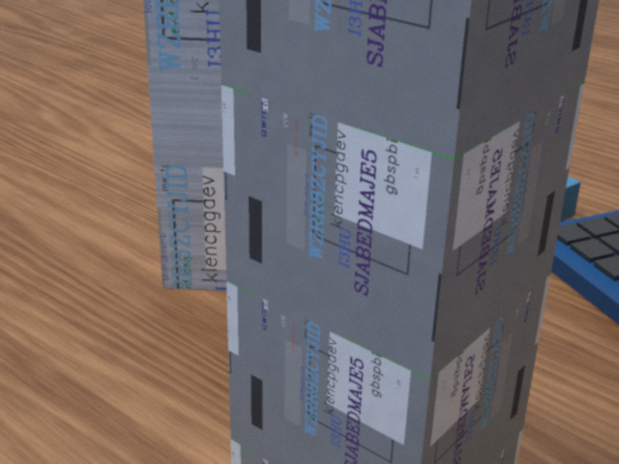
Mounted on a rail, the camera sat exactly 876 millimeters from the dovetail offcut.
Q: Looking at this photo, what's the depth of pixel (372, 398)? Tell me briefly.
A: 257 millimeters, roughly.
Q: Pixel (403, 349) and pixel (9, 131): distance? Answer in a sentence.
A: That's roughly 469 millimeters.
